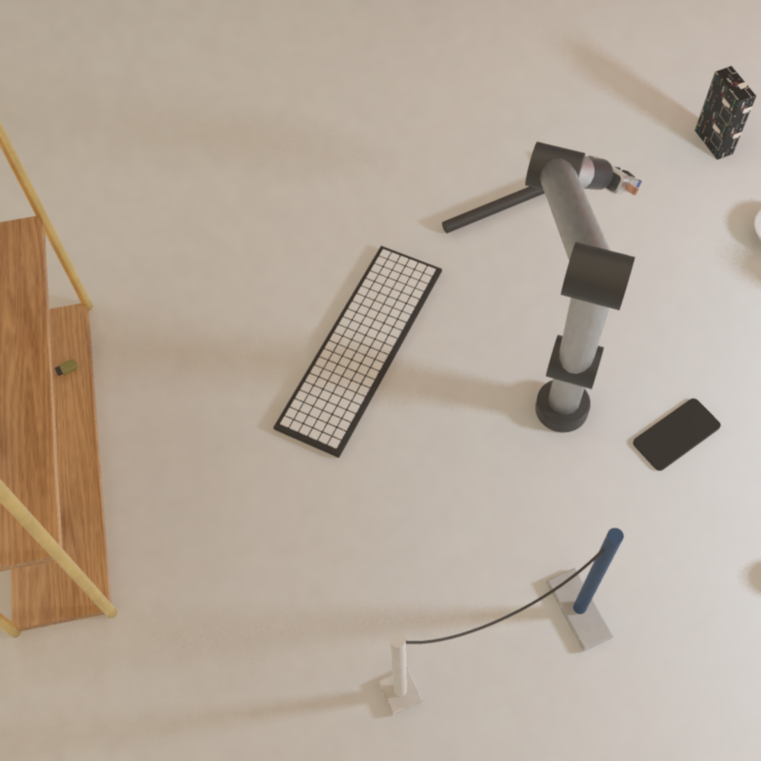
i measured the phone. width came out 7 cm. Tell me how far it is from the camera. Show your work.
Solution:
True span = 7.0 cm (from the question)
Endpoints: (664, 417), (688, 450)
Span in the image = √((688 − 664)² + (450 − 417)²) = 41 px
Focal length ≈ 1030 px
Distance = focal length × true span ÷ span in the image = 1030 × 7.0 ÷ 41 = 175.9 cm
